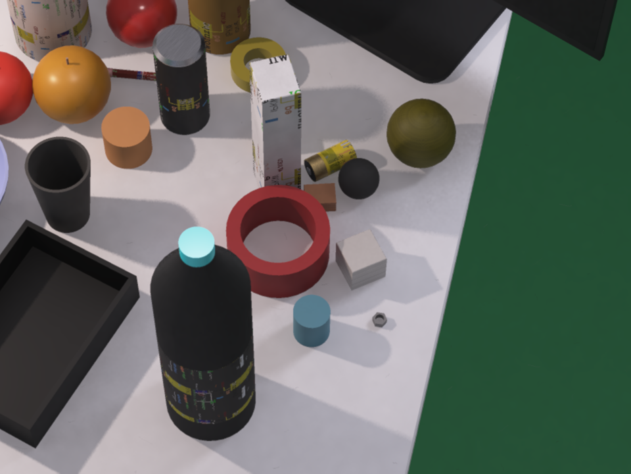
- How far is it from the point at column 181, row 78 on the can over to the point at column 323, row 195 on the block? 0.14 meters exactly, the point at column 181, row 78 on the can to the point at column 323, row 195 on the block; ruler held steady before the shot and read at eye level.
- 0.14 meters
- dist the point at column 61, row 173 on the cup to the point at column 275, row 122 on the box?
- 0.18 meters
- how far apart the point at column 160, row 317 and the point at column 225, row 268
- 0.06 meters
